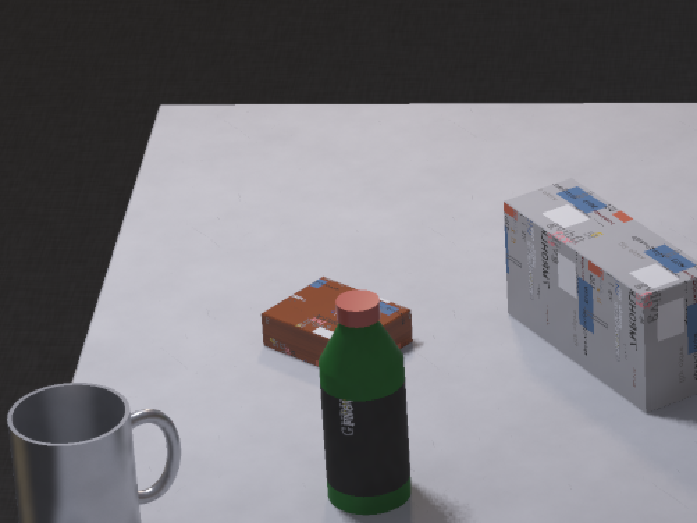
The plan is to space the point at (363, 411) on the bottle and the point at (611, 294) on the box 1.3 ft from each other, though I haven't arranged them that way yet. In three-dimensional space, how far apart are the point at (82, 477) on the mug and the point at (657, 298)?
1.4 ft
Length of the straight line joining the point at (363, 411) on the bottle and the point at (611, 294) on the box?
0.8 ft
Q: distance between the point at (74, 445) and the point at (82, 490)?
0.1 ft
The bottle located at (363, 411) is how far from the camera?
8.8 ft
